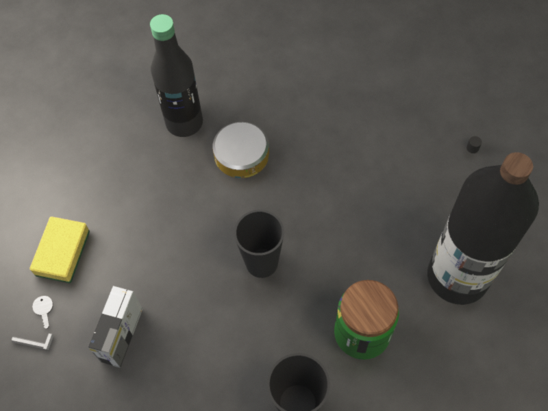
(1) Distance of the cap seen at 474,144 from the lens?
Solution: 1123 mm
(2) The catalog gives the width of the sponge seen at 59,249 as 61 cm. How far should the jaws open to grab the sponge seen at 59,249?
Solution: Roughly 61 mm. The 61 cm figure must have the wrong number or unit.
